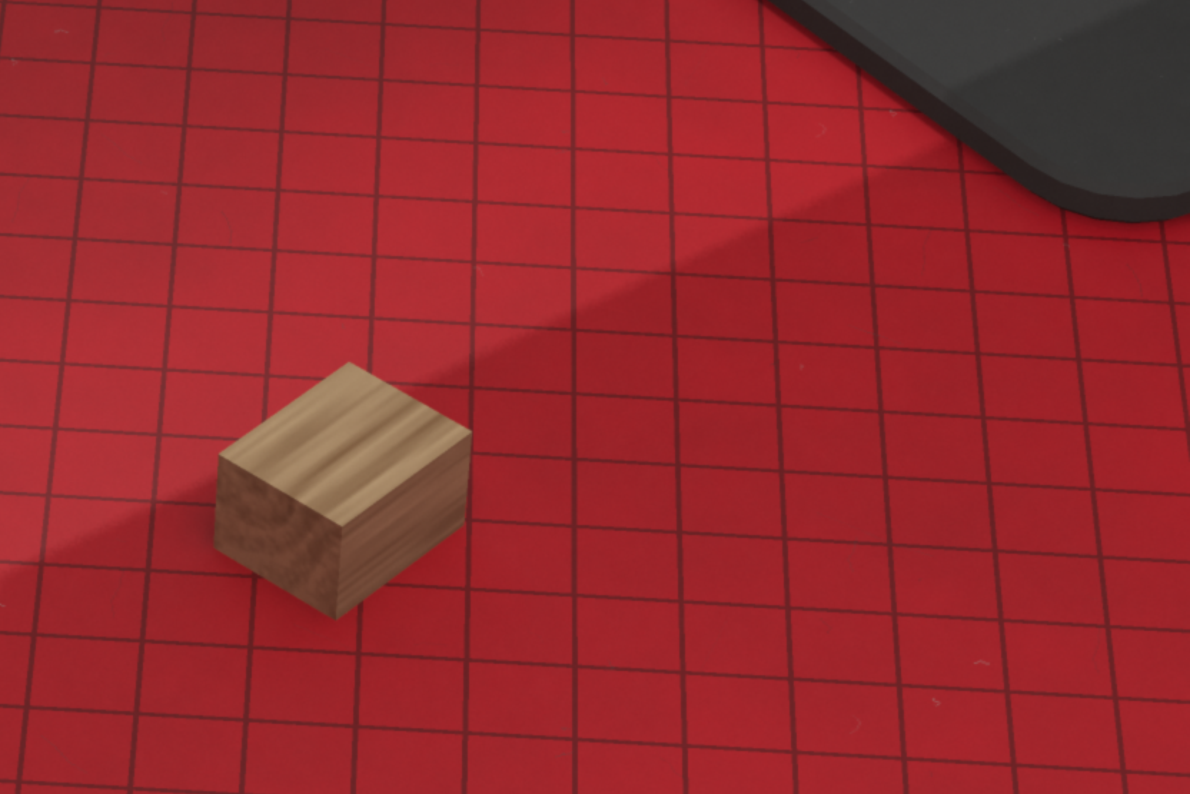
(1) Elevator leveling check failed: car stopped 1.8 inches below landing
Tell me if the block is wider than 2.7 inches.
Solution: No
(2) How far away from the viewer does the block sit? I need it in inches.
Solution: 43.8
